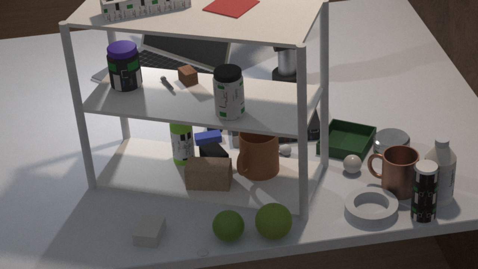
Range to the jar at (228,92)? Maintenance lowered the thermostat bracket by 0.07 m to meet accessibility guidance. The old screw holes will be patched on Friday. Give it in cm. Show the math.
True span ≈ 11.8 cm
Endpoints: (227, 64), (230, 120)
Span in the image = sqrt((230 - 227)^2 + (120 - 64)^2) = 56 px
Focal length ≈ 890 px
Distance = focal length * true span / span in the image = 890 * 11.8 / 56 = 187.5 cm
